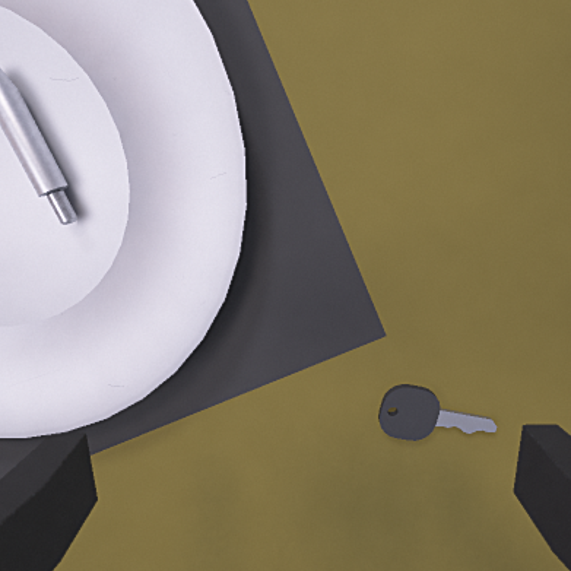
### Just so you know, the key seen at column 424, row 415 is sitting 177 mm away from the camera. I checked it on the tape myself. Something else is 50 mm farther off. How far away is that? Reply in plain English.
That would be 227 mm.

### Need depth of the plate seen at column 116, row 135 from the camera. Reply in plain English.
The camera sees the plate seen at column 116, row 135 at a depth of 155 mm.

